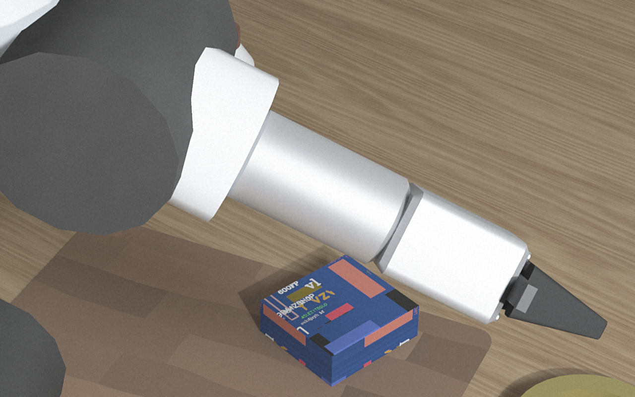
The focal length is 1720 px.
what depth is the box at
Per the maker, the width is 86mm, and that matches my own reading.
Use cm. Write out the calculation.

Real size = 8.6 cm (your figure)
Opposite edges: (285, 350), (391, 286)
Size in the image = sqrt((391 - 285)^2 + (350 - 286)^2) = 124 px
Distance from the camera = focal length * real size / size in the image = 1720 * 8.6 / 124 = 119.3 cm
